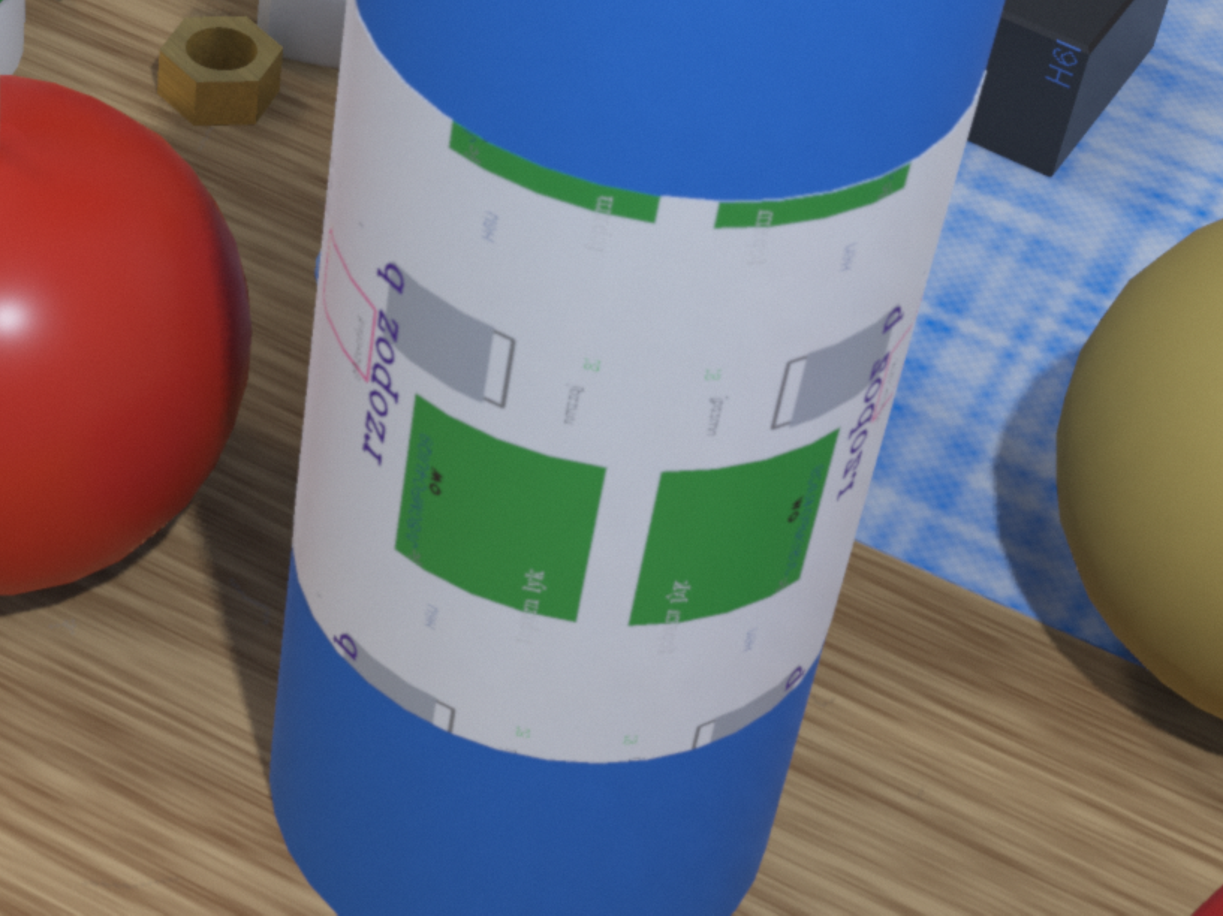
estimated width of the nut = 0.018 m.
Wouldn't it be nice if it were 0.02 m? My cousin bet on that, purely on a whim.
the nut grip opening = 0.018 m.
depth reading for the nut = 0.428 m.
